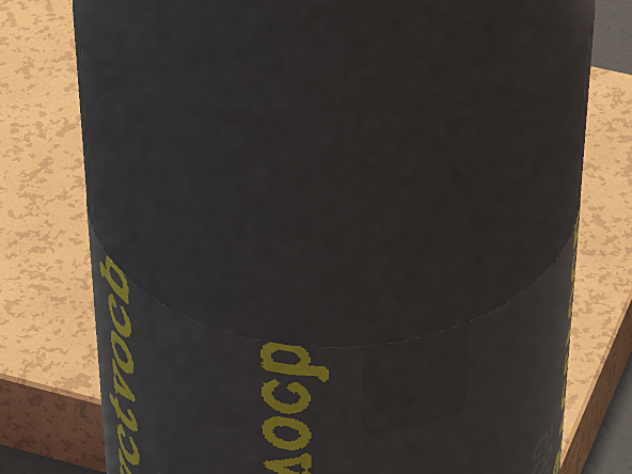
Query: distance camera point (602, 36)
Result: around 69.2 centimetres
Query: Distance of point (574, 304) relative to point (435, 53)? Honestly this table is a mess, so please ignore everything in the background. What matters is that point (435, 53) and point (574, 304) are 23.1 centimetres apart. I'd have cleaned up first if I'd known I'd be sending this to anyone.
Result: 23.1 centimetres
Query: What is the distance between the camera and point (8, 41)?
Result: around 65.5 centimetres
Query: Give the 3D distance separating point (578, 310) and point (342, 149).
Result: around 22.9 centimetres
